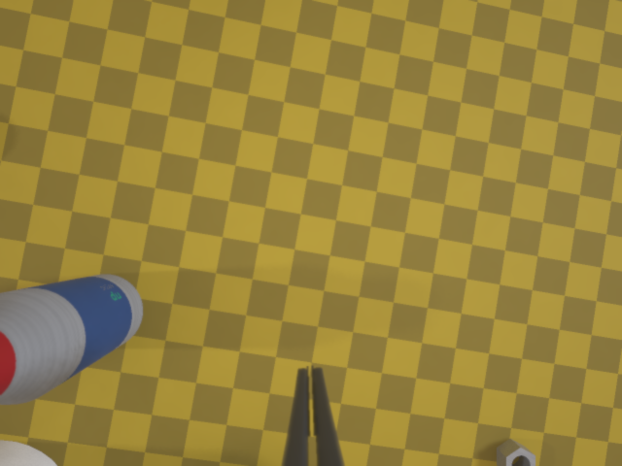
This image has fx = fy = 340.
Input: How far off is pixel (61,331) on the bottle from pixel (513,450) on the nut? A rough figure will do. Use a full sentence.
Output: Taking depth into account, pixel (513,450) on the nut and pixel (61,331) on the bottle are 10 inches apart.
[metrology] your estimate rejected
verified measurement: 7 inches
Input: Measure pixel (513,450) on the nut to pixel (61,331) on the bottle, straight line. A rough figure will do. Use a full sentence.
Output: As the crow flies, pixel (513,450) on the nut to pixel (61,331) on the bottle is 7 inches.
